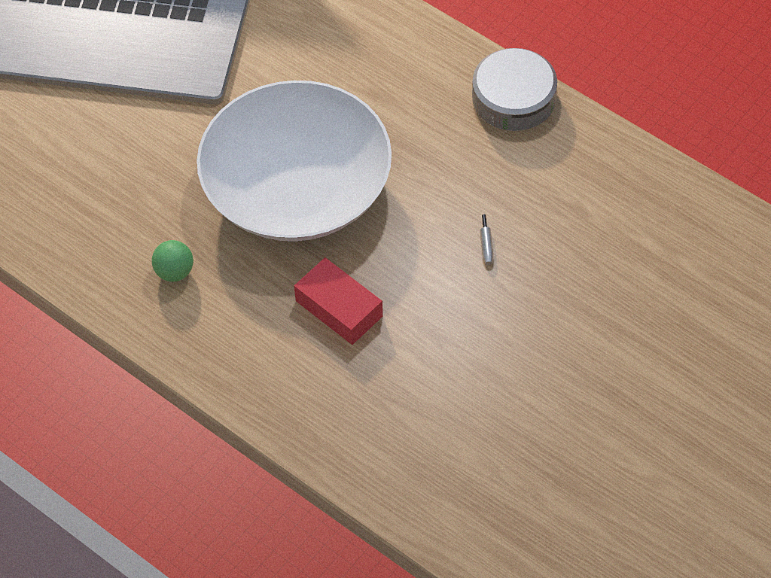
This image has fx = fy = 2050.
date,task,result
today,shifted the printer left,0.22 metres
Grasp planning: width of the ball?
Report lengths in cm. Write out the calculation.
Depth ≈ 194.8 cm
Endpoints: (157, 246), (186, 275)
Span in pixels = √((186 - 157)² + (275 - 246)²) = 41 px
True span = depth × span in pixels / focal length = 194.8 × 41 / 2050 = 3.9 cm
